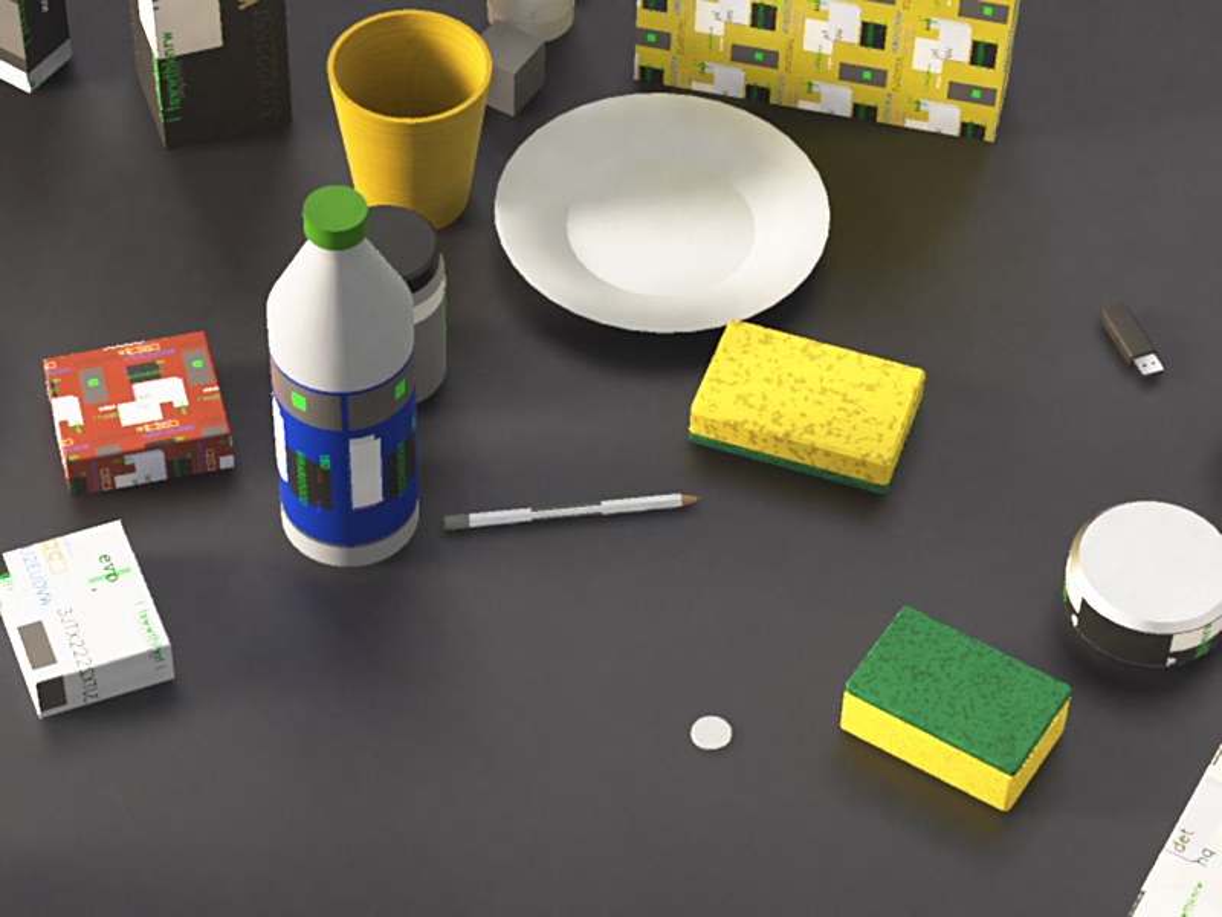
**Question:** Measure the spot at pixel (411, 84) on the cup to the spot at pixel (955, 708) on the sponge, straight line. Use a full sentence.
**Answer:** The distance from the spot at pixel (411, 84) on the cup to the spot at pixel (955, 708) on the sponge is 0.5 metres.

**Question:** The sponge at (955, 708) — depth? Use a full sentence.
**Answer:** The camera is separated from the sponge at (955, 708) by 1.7 metres.

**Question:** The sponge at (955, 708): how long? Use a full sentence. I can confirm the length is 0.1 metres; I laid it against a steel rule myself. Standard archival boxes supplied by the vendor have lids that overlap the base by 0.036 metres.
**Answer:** The longest visible dimension of the sponge at (955, 708) is 0.1 metres.

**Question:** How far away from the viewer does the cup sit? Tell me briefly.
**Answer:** The depth of the cup is 2 metres.

